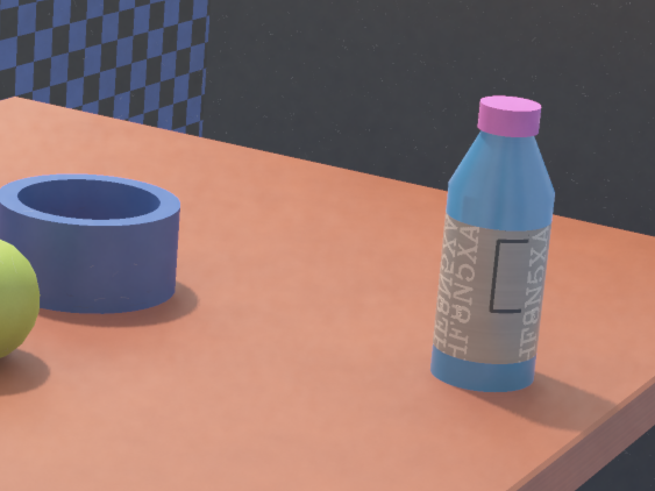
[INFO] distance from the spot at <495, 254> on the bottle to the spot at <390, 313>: 138 millimetres.
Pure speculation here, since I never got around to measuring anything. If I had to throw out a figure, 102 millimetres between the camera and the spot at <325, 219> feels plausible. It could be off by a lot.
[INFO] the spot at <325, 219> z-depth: 1412 millimetres.
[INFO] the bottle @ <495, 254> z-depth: 1124 millimetres.
